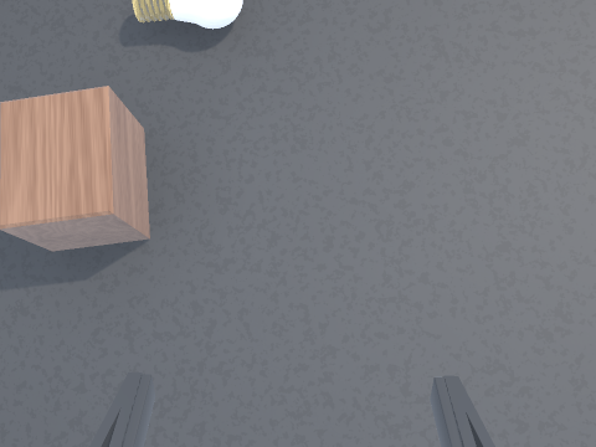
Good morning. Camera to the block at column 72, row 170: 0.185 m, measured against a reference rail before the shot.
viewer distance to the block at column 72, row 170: 0.185 m
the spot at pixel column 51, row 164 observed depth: 0.186 m
